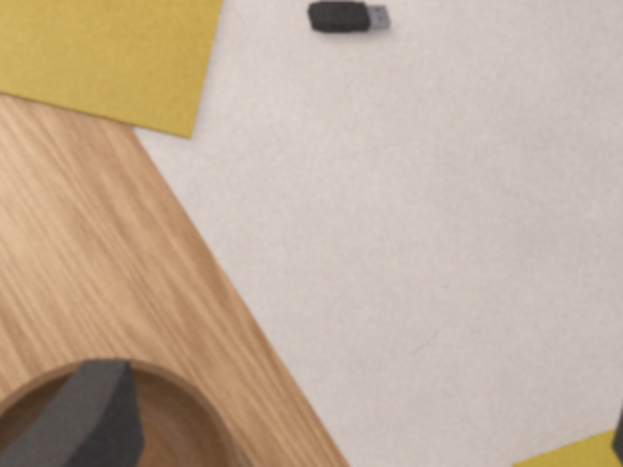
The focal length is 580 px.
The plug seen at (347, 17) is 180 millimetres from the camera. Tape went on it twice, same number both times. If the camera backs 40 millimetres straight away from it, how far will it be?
220 millimetres
